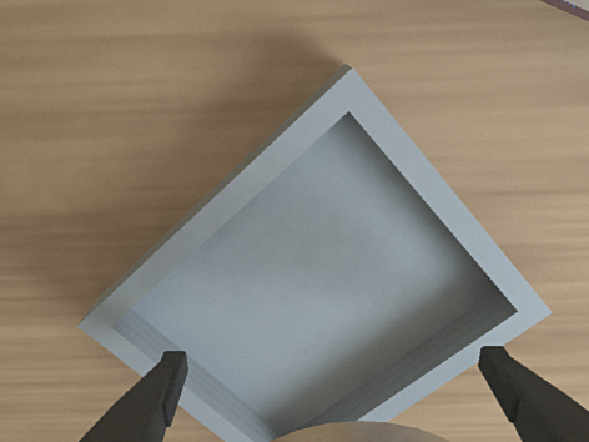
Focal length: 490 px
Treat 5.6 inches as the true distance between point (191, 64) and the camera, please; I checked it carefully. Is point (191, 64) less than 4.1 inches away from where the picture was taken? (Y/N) N.
